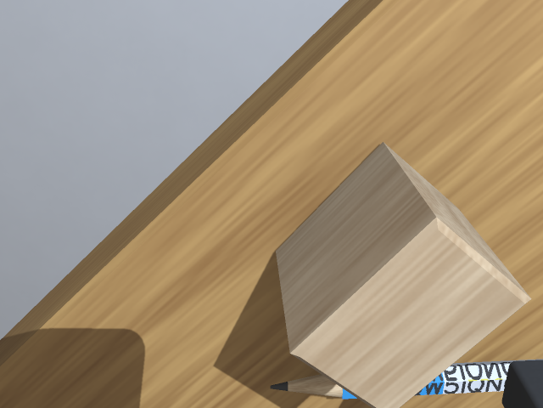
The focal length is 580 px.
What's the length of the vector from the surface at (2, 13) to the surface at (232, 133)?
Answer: Just about 0.772 m.
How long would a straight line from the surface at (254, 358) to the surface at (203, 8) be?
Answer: Just about 0.715 m.
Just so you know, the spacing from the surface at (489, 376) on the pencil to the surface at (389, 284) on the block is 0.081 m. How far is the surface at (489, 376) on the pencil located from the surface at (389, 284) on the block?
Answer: It comes to 0.081 m.
